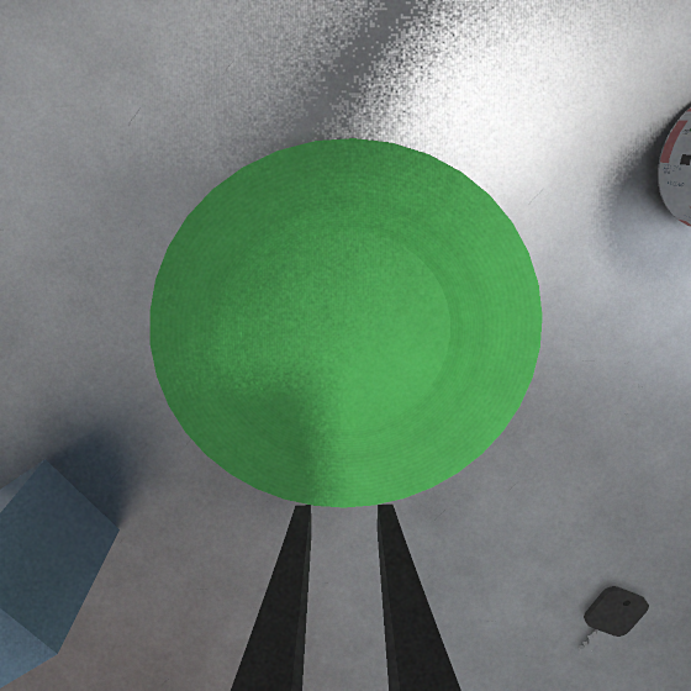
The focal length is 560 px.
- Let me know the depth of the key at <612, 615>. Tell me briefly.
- The camera is separated from the key at <612, 615> by 29.9 cm.
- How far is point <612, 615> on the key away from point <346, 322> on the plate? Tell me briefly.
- Straight-line distance, point <612, 615> on the key to point <346, 322> on the plate: 22.1 cm.
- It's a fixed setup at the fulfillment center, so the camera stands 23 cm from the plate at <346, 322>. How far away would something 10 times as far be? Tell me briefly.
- That would be 230 cm.
